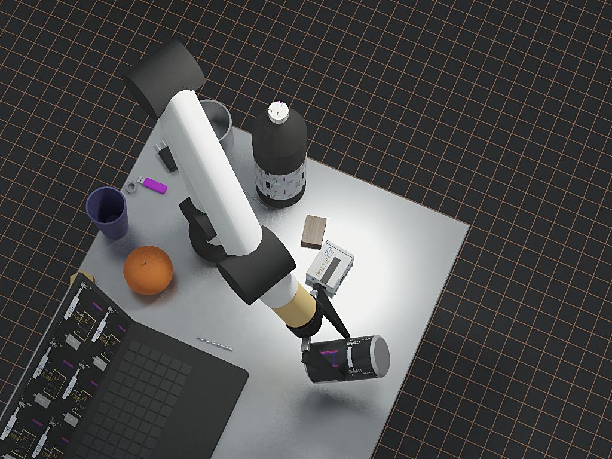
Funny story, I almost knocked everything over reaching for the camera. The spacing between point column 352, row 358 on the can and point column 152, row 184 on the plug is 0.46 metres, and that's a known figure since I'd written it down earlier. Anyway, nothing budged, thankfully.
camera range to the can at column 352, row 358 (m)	1.69
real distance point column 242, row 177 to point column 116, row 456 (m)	0.48
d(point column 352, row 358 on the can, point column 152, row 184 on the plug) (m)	0.46
